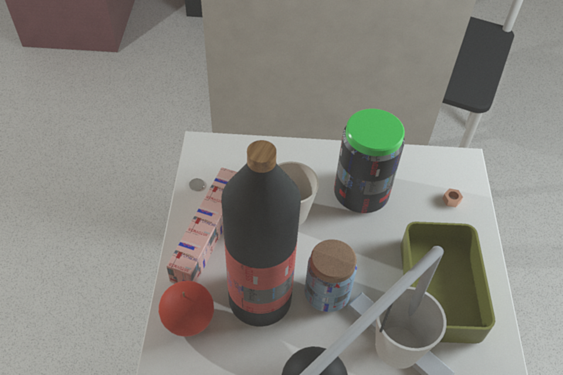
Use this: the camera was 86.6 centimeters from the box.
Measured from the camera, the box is 86.6 centimeters away.
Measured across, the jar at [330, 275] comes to 6.2 centimeters.
